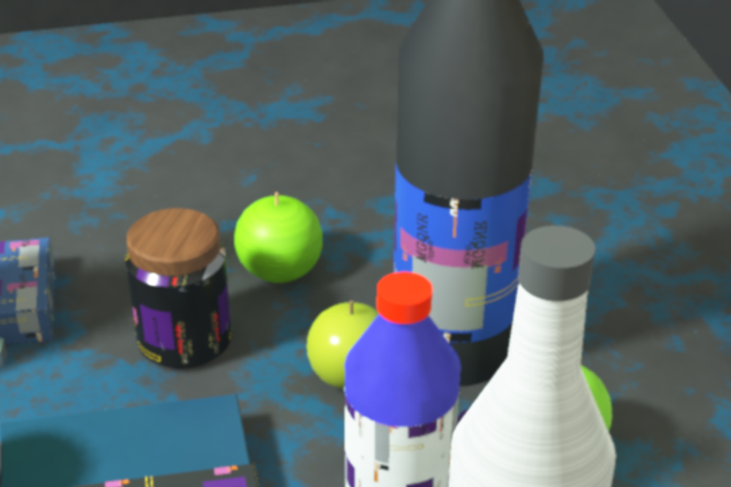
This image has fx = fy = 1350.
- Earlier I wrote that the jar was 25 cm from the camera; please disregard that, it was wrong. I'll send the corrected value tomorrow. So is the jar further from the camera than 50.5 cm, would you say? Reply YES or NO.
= YES
